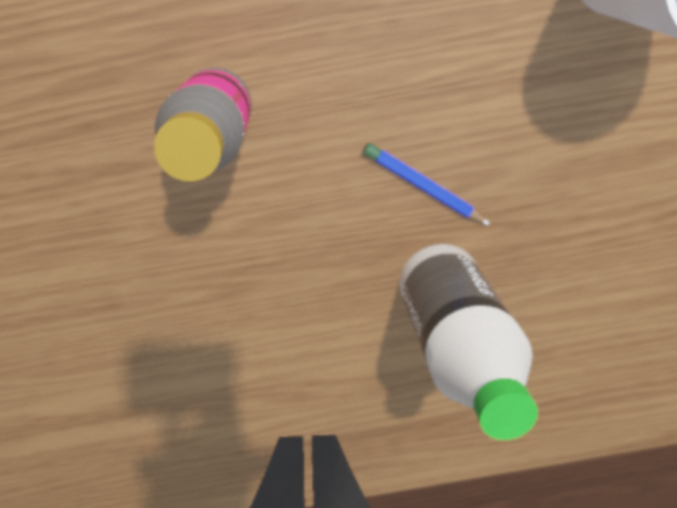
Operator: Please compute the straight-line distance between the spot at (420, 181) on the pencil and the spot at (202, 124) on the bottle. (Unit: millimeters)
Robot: 181
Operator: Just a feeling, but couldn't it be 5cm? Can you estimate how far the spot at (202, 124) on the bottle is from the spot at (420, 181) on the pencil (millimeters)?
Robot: 181
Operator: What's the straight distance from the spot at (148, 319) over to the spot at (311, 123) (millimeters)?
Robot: 192
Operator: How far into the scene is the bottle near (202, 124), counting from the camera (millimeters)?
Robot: 261
